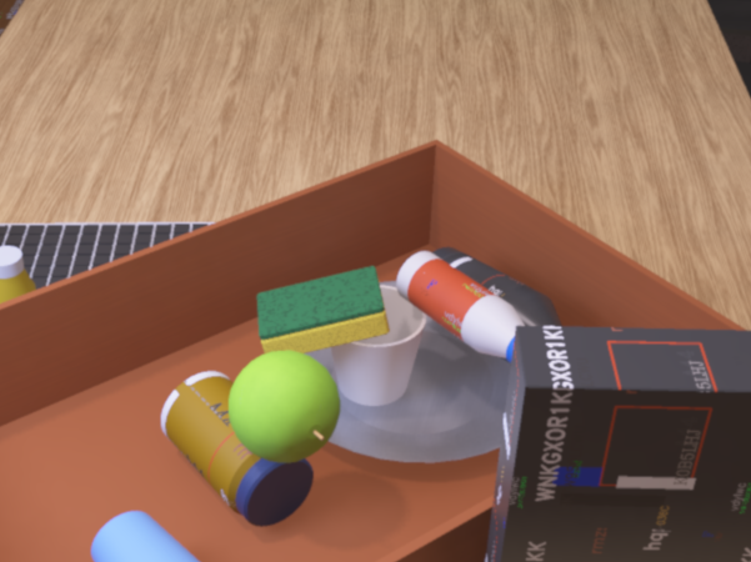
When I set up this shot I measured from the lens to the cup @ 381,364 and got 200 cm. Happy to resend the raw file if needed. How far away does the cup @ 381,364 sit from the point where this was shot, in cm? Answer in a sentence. The camera depth at the cup @ 381,364 is 200 cm.
